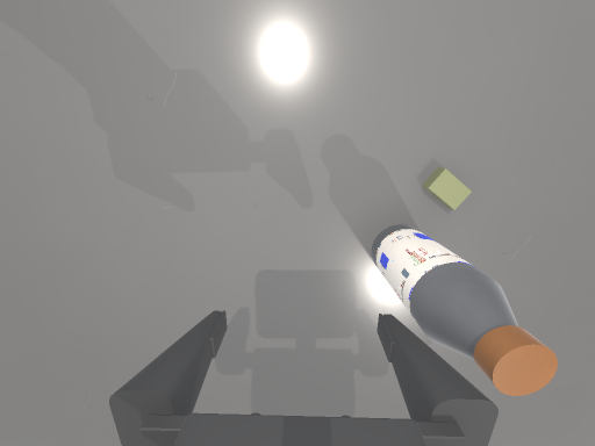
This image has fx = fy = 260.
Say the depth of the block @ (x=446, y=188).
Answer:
The camera is 23.2 cm from the block @ (x=446, y=188).
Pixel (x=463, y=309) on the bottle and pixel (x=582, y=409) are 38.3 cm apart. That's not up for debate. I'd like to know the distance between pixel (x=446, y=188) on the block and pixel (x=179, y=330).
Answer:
Straight line: 31 cm.
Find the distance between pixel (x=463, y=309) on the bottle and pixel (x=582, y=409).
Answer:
I get 38.3 cm.
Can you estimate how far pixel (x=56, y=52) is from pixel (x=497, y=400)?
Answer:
Straight line: 58.6 cm.
